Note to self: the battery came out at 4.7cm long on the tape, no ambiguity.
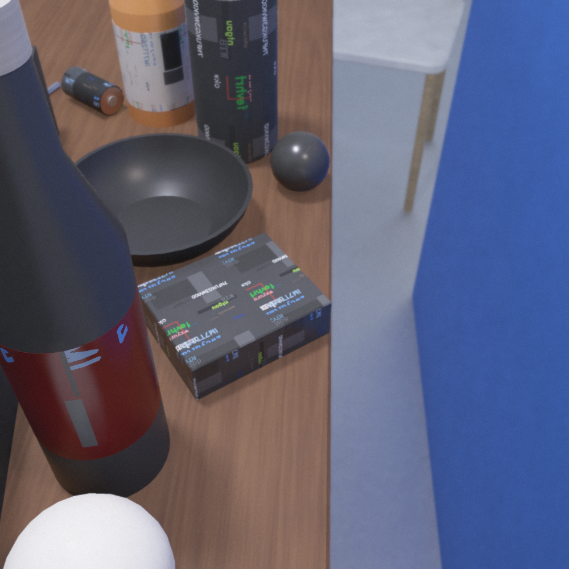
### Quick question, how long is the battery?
4.7cm

